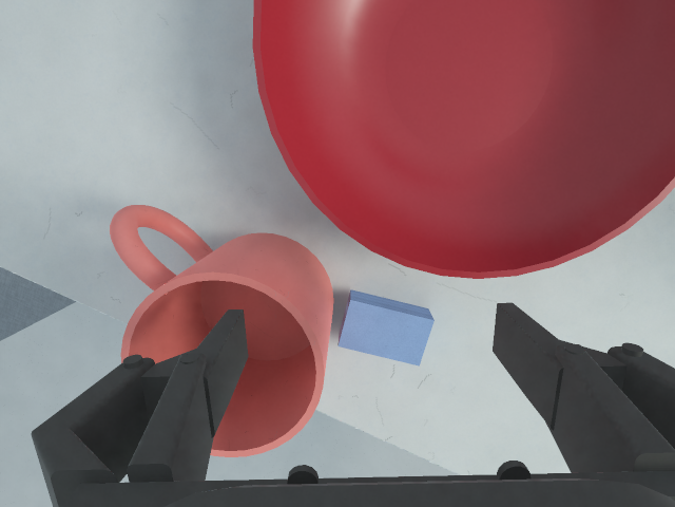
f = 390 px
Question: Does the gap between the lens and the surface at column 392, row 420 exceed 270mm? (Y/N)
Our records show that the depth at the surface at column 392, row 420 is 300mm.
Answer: Y

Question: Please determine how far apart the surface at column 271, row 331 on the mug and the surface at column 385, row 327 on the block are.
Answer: 83mm

